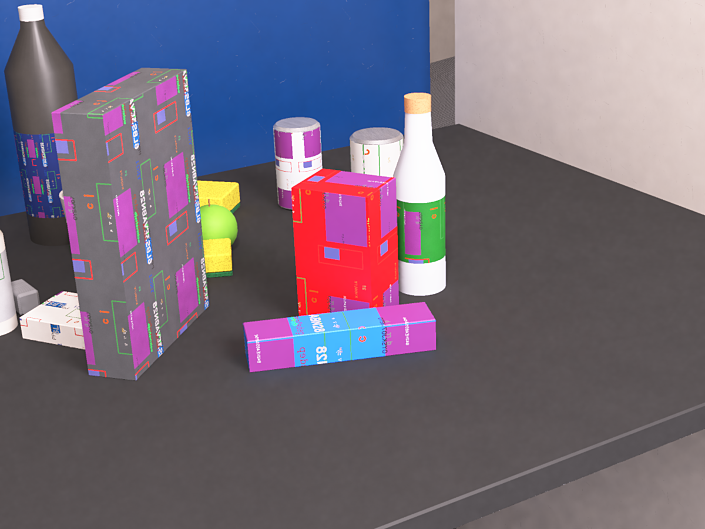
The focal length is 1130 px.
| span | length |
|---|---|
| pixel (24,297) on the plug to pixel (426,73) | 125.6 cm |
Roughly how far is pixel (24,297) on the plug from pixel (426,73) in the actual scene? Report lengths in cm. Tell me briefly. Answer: 125.6 cm, as you mentioned.
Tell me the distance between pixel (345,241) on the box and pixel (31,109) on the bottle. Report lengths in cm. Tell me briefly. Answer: Straight line: 63.2 cm.
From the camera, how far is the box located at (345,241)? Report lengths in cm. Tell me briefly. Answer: It's 149.6 cm away.
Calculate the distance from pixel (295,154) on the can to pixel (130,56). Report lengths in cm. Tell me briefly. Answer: Straight line: 48.4 cm.
